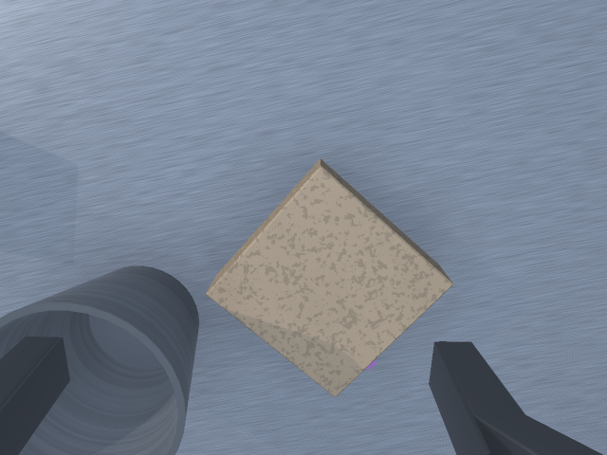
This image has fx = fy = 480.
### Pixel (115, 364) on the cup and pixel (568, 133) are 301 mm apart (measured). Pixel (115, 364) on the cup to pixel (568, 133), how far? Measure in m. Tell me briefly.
Based on your figure, 0.301 m.

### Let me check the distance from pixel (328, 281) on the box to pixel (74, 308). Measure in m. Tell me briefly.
0.122 m

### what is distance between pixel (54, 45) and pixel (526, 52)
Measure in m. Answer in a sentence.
It comes to 0.255 m.

